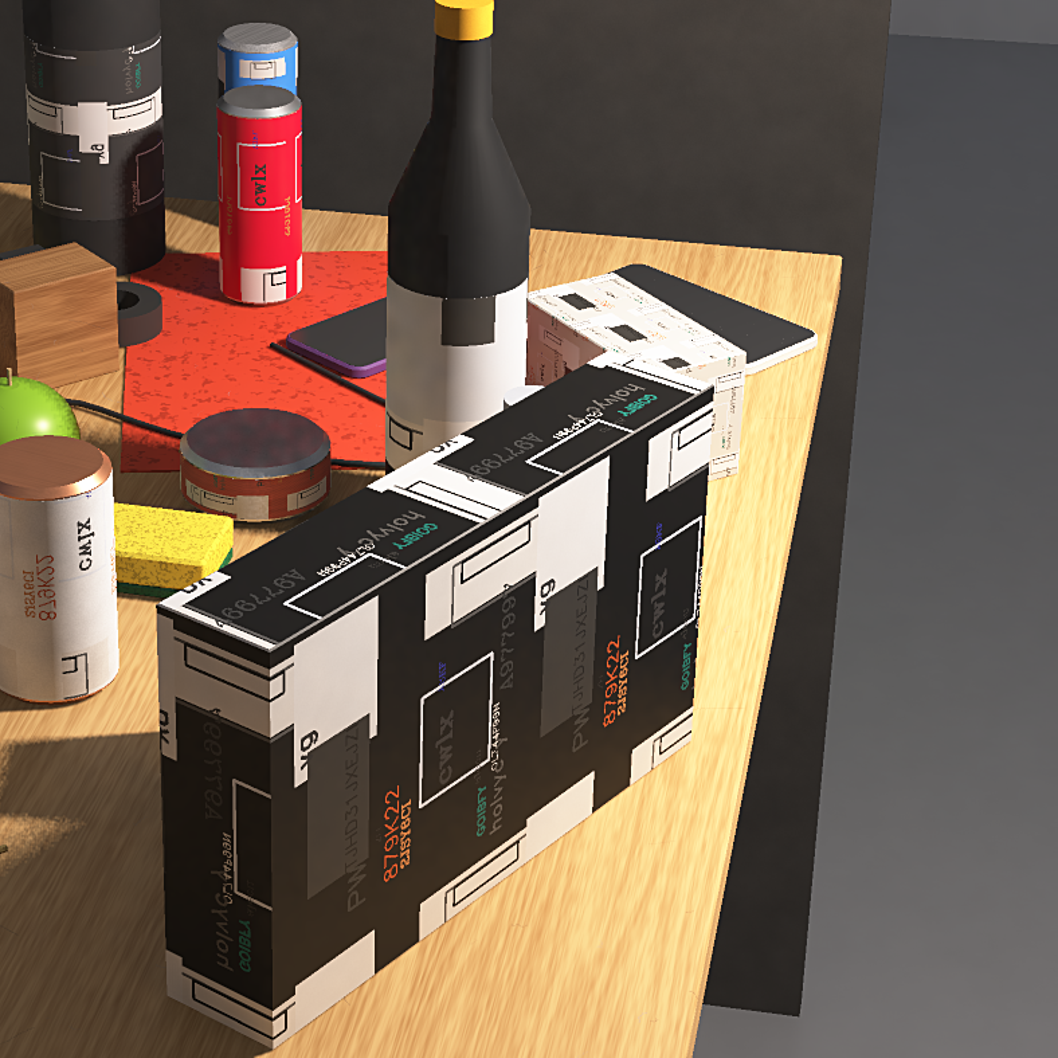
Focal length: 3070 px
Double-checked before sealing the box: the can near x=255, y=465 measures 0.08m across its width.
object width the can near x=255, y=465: 0.08m.
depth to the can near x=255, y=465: 1.62m.
